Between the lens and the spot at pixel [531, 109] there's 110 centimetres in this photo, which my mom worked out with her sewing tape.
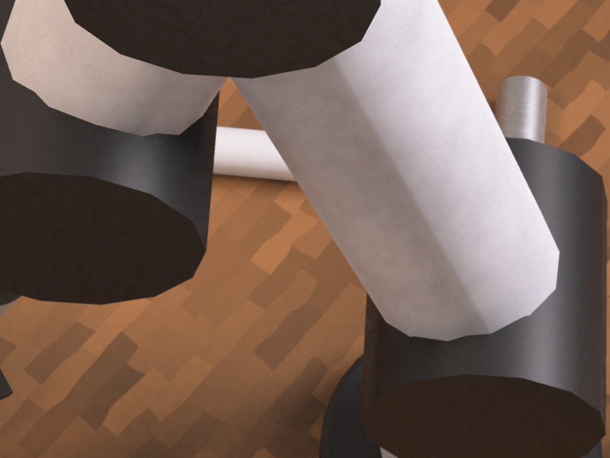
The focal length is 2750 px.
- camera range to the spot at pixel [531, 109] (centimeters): 110
